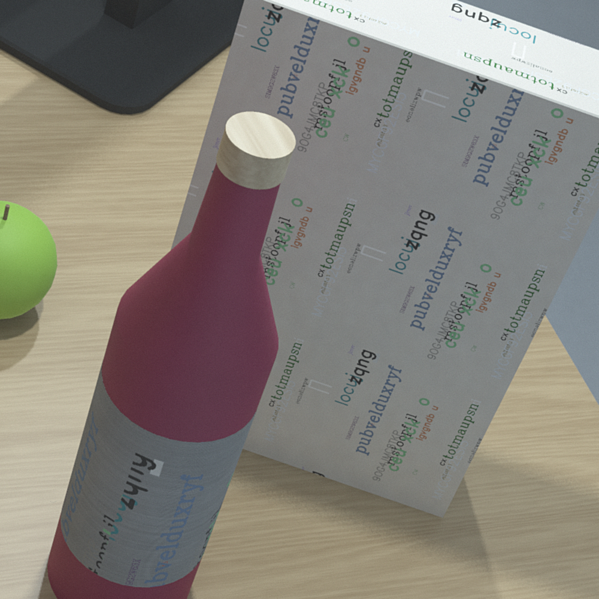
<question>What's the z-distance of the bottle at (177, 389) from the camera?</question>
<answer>approx. 78.6 cm</answer>
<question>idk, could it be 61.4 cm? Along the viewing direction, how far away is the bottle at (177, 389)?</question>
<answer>approx. 78.6 cm</answer>
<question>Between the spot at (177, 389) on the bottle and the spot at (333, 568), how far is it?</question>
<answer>approx. 23 cm</answer>
